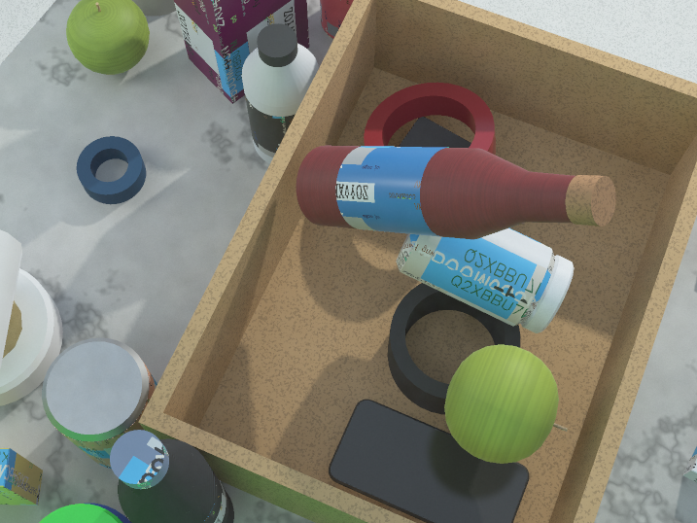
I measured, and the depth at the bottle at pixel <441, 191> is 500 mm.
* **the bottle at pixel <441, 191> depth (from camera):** 500 mm.
